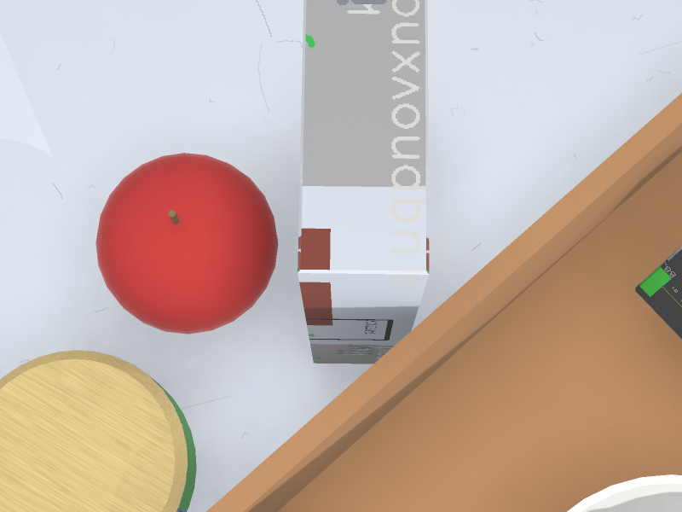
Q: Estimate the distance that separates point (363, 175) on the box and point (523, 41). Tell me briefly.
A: Roughly 8.3 inches in a straight line.
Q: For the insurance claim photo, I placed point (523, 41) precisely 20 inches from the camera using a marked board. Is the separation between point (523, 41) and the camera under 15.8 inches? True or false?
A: False.
